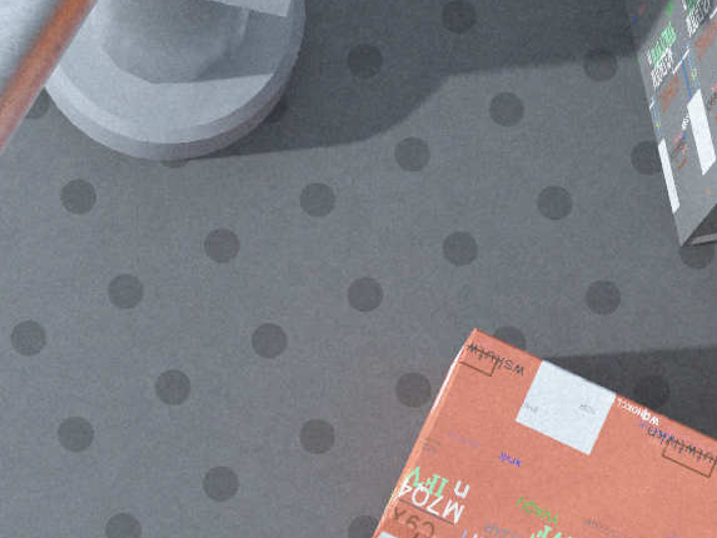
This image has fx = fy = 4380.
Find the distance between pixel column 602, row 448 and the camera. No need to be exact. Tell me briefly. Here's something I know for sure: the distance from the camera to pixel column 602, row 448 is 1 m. The answer is 1 m.
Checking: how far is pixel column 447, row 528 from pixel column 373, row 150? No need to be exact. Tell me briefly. 0.1 m
